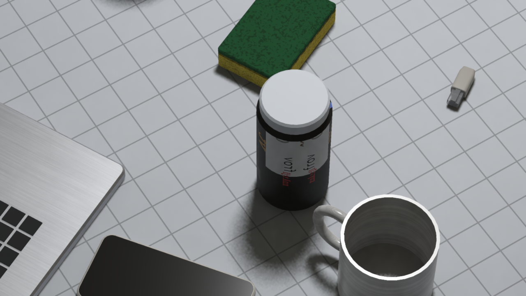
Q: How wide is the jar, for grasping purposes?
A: Approx. 0.07m
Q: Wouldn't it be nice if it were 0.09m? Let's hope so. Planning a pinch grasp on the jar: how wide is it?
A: Approx. 0.07m
